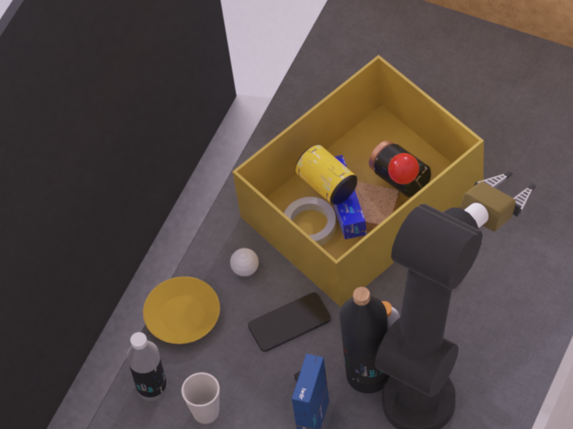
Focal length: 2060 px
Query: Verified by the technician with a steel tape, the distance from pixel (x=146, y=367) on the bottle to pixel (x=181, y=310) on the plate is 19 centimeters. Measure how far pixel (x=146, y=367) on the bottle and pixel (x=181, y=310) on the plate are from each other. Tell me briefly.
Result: From what you told me, 19 centimeters.
